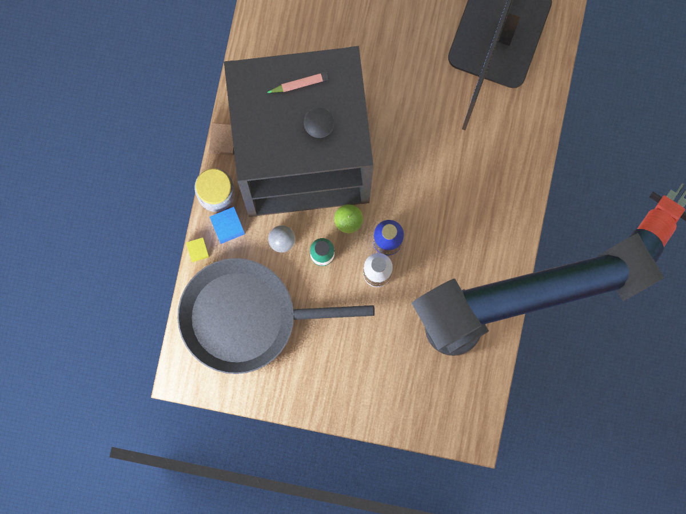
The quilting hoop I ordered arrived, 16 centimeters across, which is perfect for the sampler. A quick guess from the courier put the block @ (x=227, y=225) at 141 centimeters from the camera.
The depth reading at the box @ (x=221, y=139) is 442 centimeters.
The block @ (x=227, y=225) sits 437 centimeters from the camera.
